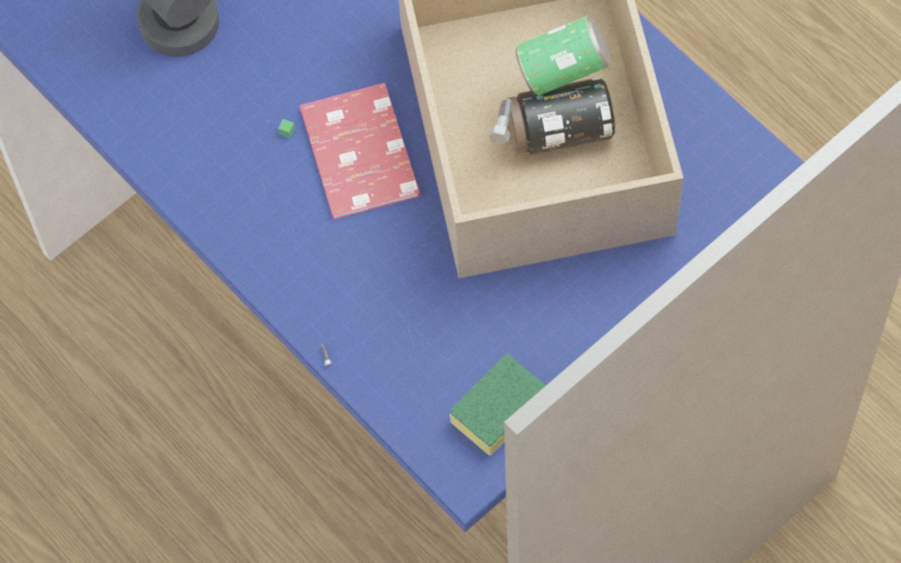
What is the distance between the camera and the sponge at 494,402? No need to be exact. 333 cm
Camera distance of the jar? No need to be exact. 345 cm
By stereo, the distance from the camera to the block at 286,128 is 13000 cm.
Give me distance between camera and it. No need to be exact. Roughly 353 cm. The 13000 cm figure must have the wrong number or unit.
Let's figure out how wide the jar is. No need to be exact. 8 cm
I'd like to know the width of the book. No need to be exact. 12 cm
